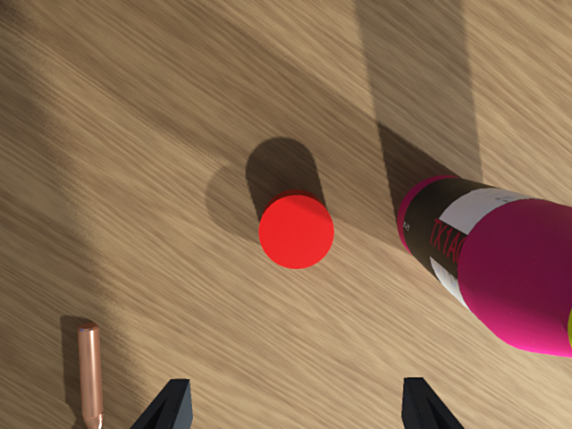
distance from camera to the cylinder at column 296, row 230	9.8 inches
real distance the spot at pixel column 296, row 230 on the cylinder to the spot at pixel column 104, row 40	5.5 inches
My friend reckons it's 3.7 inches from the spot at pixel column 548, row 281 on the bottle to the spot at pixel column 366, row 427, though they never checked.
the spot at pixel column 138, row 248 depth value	10.9 inches
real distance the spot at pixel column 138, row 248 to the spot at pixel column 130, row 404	3.7 inches
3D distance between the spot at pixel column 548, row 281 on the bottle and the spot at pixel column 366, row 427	7.6 inches
